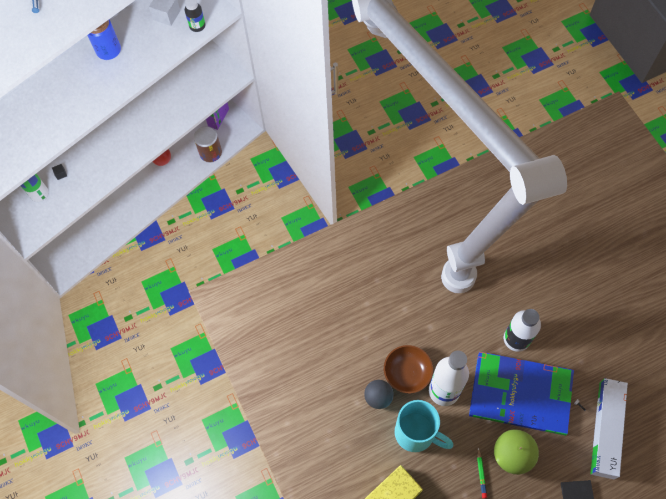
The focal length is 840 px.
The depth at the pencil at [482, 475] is 1.54m.
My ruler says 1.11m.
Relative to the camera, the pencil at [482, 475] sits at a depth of 1.11m.
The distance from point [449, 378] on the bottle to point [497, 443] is 0.13m.
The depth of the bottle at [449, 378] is 1.05m.
